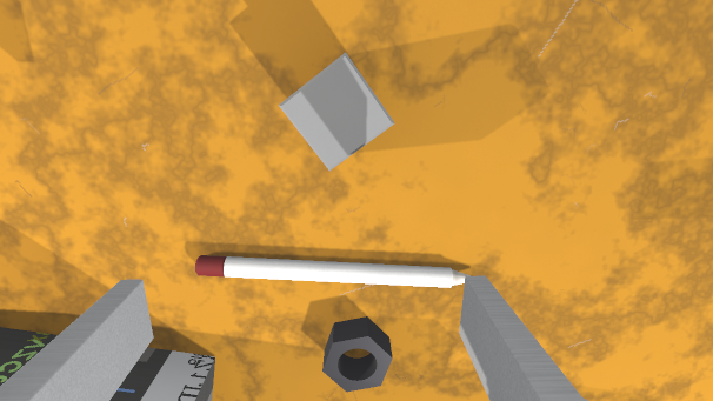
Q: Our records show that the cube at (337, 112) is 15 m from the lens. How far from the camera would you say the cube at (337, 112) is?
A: 15 m can't be right. It looks like about 14.8 centimeters.
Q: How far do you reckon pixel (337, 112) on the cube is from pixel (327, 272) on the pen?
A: Roughly 8.3 centimeters.
